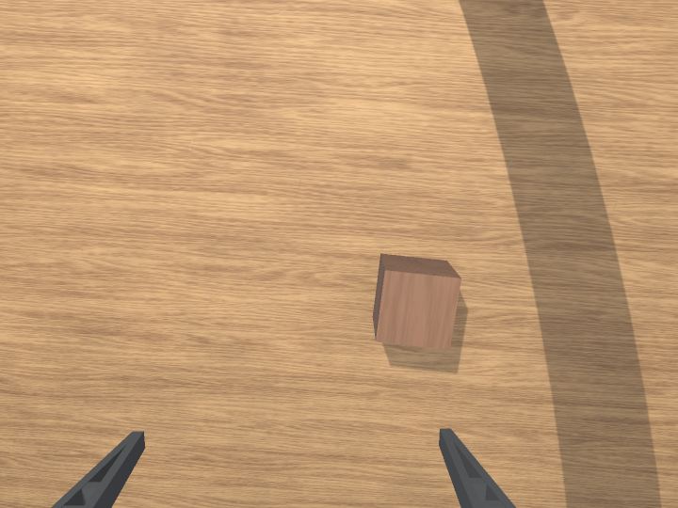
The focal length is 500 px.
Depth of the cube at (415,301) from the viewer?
42 centimeters

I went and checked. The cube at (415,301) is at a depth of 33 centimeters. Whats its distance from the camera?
33 centimeters

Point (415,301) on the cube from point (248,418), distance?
18 centimeters

